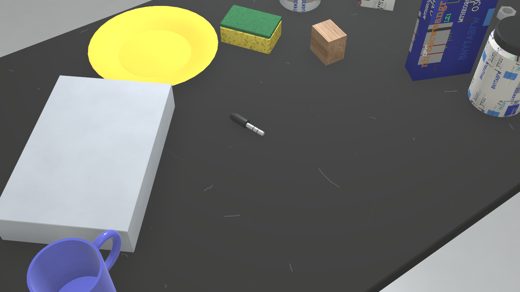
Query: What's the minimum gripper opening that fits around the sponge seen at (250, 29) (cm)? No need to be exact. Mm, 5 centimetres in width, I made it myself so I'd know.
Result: 5 centimetres
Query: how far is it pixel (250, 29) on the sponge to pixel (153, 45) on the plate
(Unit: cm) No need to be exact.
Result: 12 centimetres
